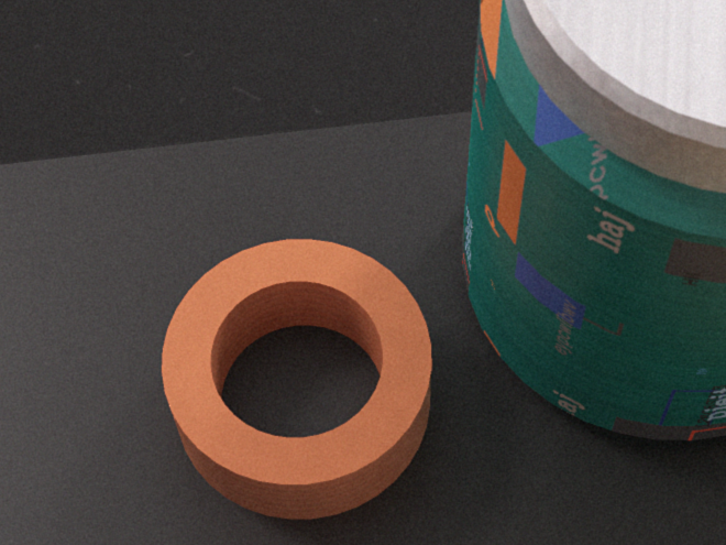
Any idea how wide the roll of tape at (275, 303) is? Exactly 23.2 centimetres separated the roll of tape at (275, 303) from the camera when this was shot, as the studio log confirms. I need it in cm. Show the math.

Distance = 23.2 cm, as given
Edges: (163, 379), (430, 379)
Apparent span = 430 - 163 = 267 px
Focal length: about 1560 px
Actual span = distance * apparent span / focal length = 23.2 * 267 / 1560 = 4.0 cm
